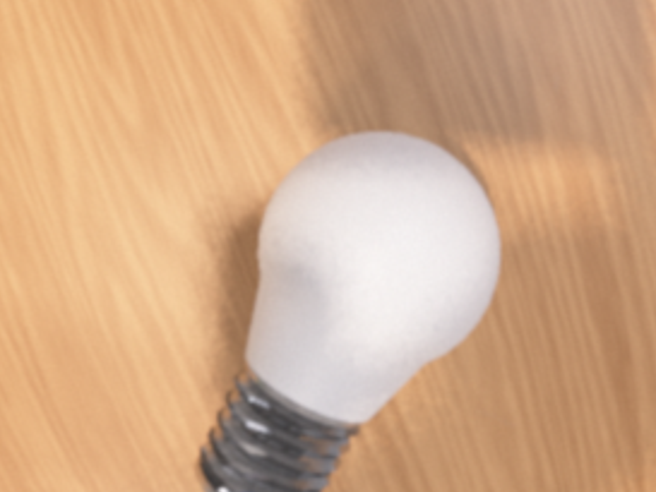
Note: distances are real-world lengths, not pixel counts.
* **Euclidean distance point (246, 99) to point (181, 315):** 48 millimeters
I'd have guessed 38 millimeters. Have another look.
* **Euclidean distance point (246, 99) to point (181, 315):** 48 millimeters
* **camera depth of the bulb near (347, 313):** 98 millimeters
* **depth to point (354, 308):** 97 millimeters
